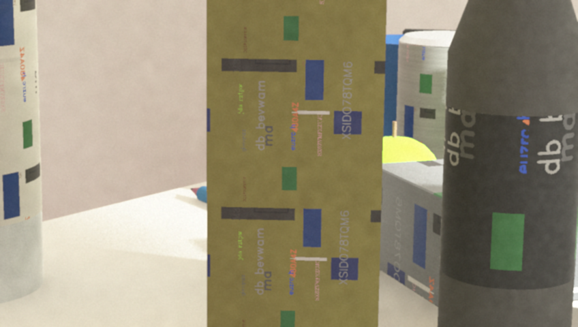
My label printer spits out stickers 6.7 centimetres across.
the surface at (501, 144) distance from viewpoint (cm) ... 52.8
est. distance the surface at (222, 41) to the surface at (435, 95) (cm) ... 41.1
